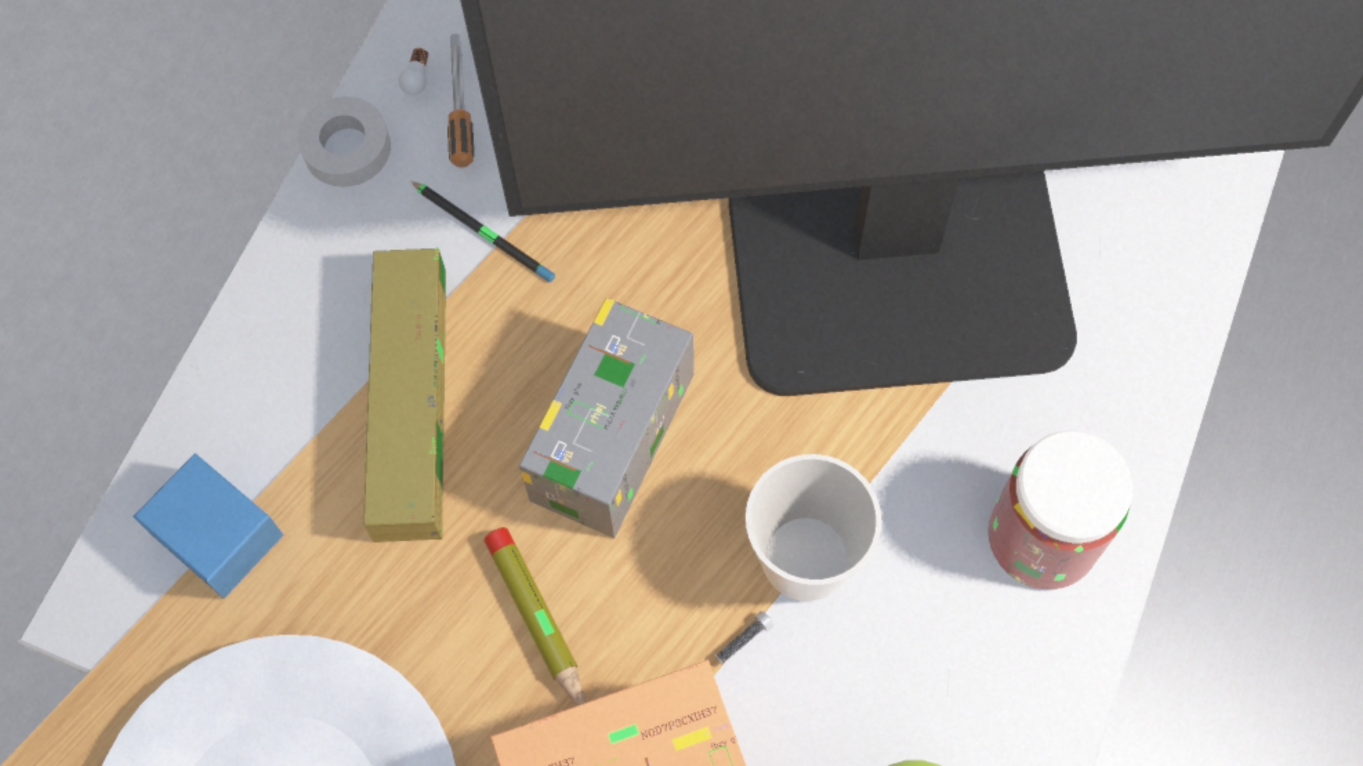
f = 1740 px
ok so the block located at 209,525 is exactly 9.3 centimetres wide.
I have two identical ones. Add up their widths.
18.6 centimetres.
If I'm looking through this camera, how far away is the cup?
136.3 centimetres.
